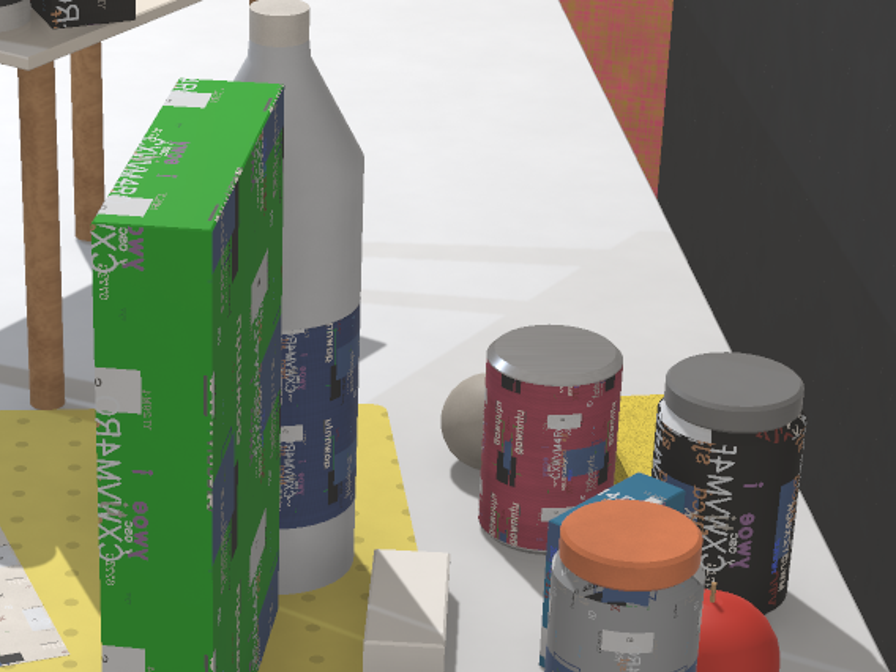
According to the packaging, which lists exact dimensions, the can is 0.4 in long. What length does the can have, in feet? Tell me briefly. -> About 0.4 feet, going by the photo. Is 0.4 in a typo?
